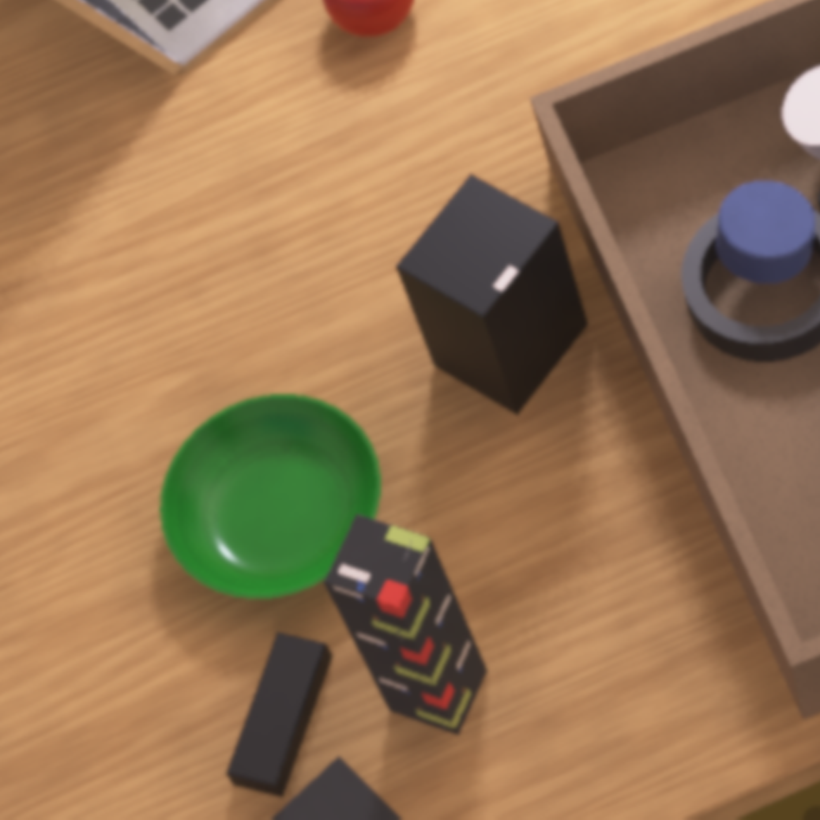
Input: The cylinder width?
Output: 0.06 metres
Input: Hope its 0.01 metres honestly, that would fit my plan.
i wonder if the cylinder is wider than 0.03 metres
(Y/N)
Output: Y
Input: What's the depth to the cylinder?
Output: 1.81 metres
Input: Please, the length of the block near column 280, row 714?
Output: 0.09 metres
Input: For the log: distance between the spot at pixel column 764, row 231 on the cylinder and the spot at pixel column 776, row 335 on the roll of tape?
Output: 0.06 metres
